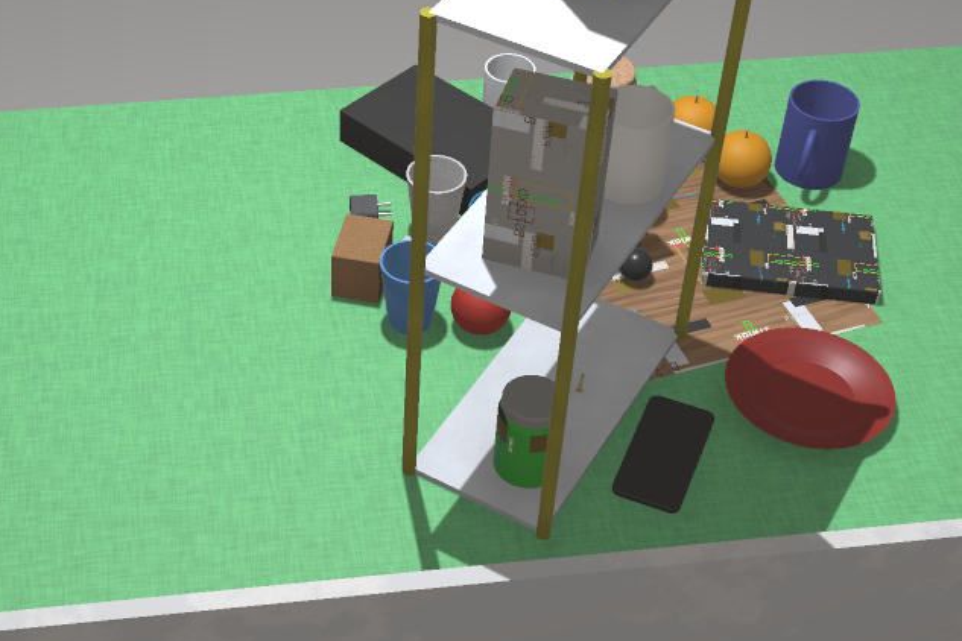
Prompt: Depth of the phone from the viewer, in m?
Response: 1.77 m.

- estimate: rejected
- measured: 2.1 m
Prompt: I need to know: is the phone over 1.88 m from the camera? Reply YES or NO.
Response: YES.

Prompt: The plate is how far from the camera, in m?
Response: 2.19 m.

